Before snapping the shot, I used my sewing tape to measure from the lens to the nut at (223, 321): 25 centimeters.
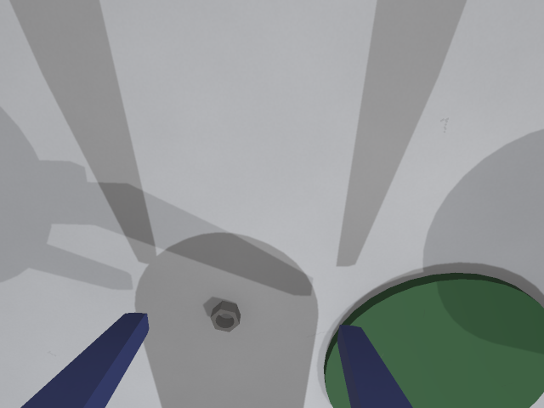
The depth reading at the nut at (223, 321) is 25 centimeters.
